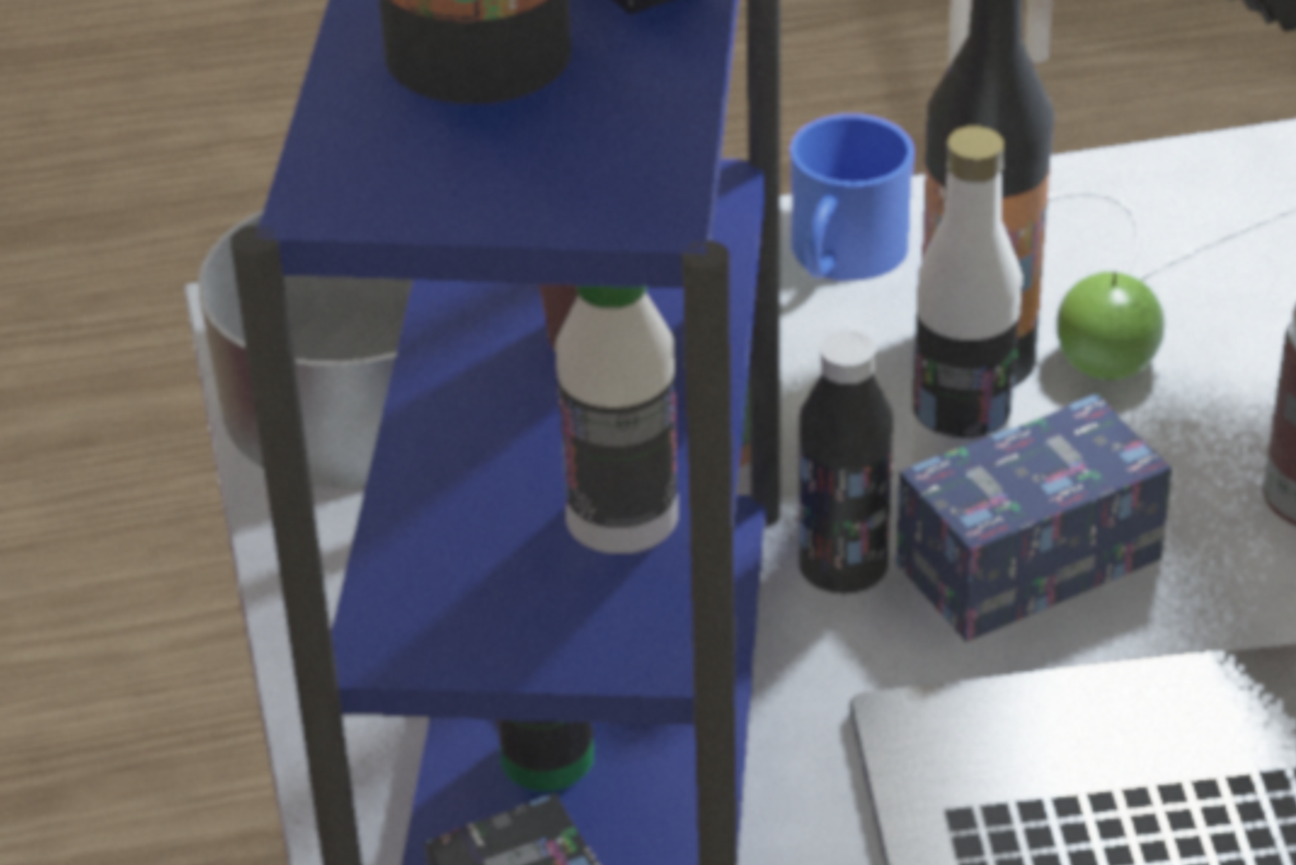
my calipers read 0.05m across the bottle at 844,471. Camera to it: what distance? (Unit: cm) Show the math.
Actual size = 5.0 cm (from the question)
Opposite edges: (801, 460), (890, 463)
Apparent size = sqrt((890 - 801)^2 + (463 - 460)^2) = 89 px
Focal length: about 2970 px
Distance from the camera = focal length * actual size / apparent size = 2970 * 5.0 / 89 = 166.9 cm
